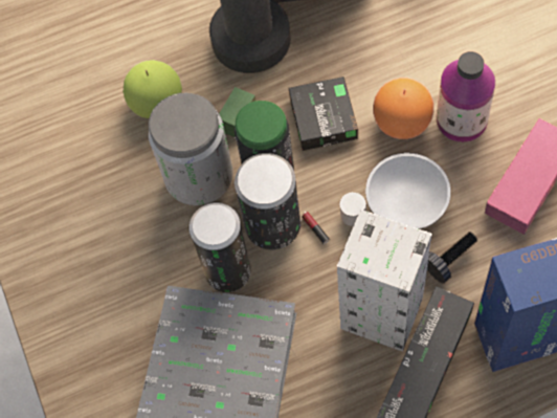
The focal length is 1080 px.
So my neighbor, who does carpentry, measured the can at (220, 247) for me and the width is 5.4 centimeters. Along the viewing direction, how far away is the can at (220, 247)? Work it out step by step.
Real size ≈ 5.4 cm (your figure)
Edges: (197, 253), (244, 242)
Apparent size = √((244 - 197)² + (253 - 242)²) = 48 px
Depth = focal length · real size / apparent size = 1080 · 5.4 / 48 = 121.5 cm
